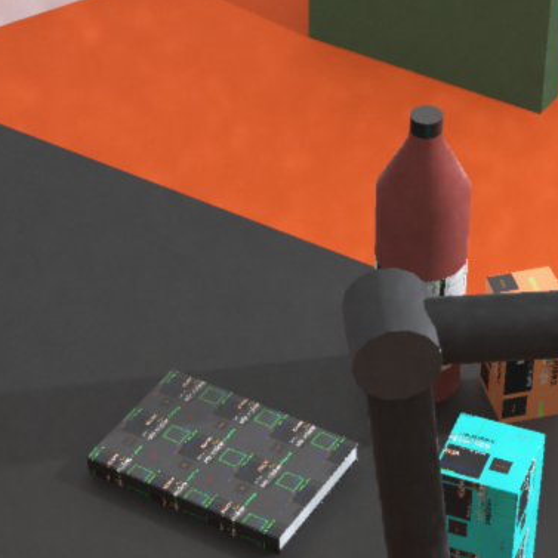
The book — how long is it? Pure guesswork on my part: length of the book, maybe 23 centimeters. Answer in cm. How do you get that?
Distance from the camera ≈ 182.7 cm
Edge pixels: (126, 415), (323, 501)
Apparent size = √((323 − 126)² + (501 − 415)²) = 215 px
Focal length ≈ 1930 px
True size = distance from the camera × apparent size / focal length = 182.7 × 215 / 1930 = 20.4 cm
